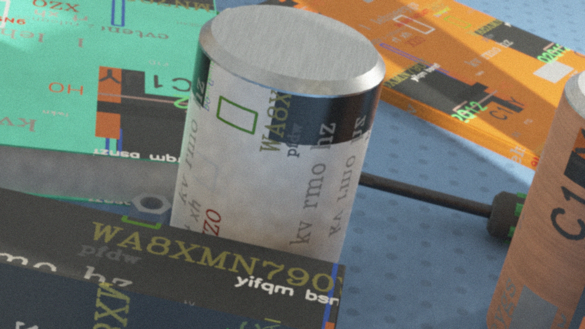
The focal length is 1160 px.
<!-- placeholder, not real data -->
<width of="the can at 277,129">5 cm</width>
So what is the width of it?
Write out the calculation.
Distance ~ 45.6 cm
Endpoints: (188, 106), (367, 147)
Span in the image = sqrt((367 - 188)**2 + (147 - 106)**2) = 184 px
Actual span = distance * span in the image / focal length = 45.6 * 184 / 1160 = 7.2 cm
